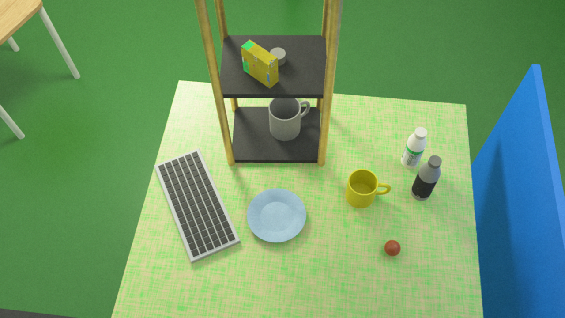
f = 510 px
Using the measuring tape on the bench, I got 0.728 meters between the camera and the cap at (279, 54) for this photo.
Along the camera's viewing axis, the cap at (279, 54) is 0.728 meters out.
